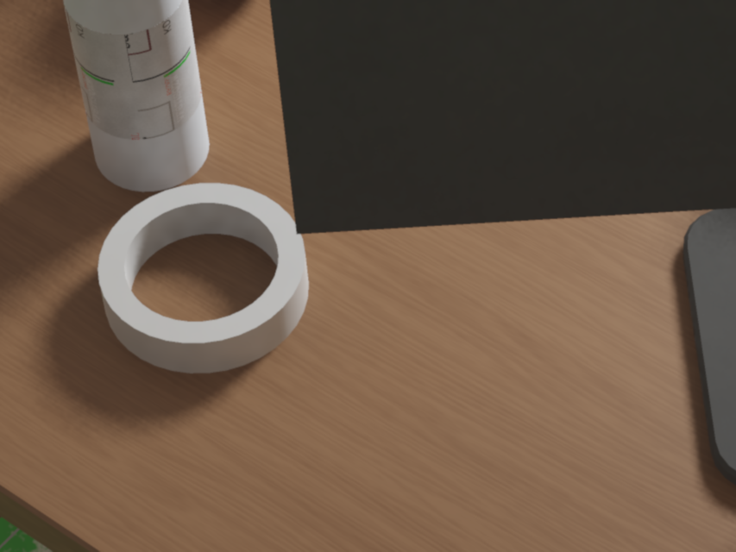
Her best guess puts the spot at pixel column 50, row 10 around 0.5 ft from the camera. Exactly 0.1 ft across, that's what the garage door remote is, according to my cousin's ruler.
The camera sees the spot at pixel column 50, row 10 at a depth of 4.7 ft.
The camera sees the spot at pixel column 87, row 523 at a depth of 4 ft.
